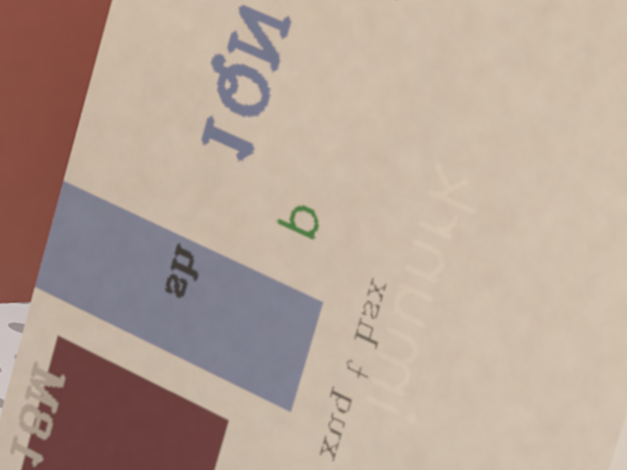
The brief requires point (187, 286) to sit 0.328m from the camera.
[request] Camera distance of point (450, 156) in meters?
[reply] Approx. 0.344m.
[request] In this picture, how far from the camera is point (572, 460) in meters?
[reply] Approx. 0.339m.
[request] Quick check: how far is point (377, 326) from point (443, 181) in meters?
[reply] Approx. 0.018m.
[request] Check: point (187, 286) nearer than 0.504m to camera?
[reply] Yes.
